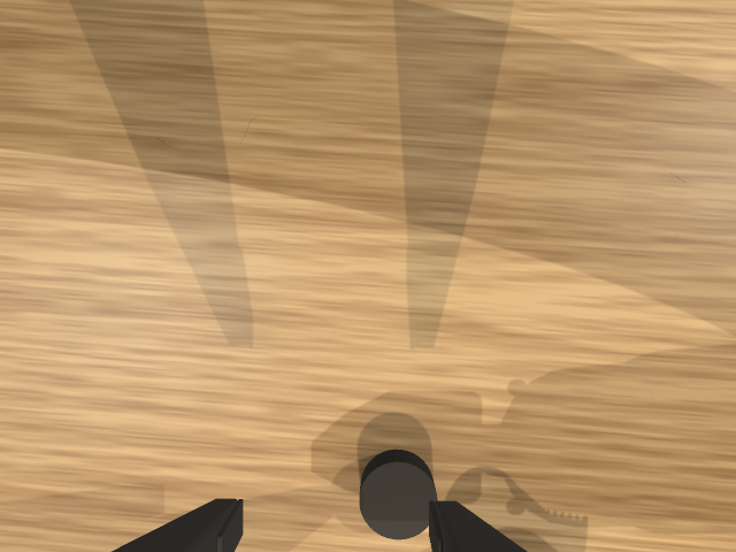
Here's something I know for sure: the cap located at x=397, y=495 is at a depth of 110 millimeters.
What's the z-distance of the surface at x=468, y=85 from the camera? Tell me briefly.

Depth: 116 millimeters.

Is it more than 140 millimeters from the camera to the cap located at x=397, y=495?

No

